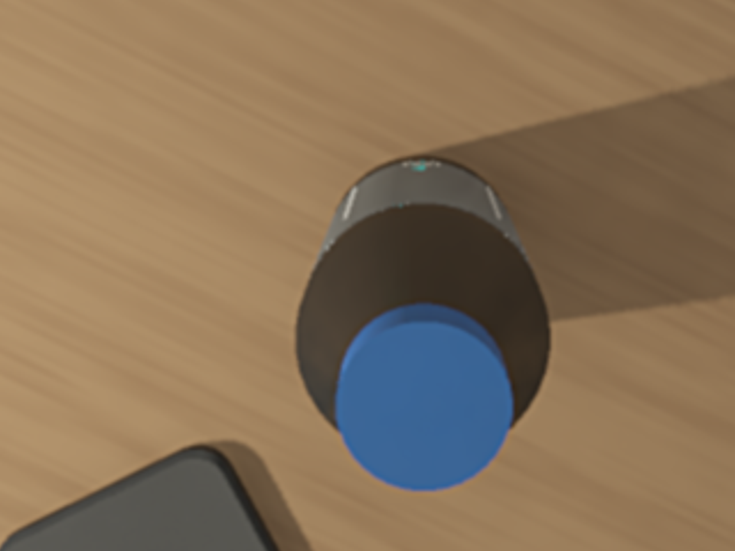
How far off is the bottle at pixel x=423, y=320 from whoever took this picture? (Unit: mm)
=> 225 mm
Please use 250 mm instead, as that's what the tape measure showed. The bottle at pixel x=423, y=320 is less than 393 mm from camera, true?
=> yes
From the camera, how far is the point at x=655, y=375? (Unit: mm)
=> 419 mm
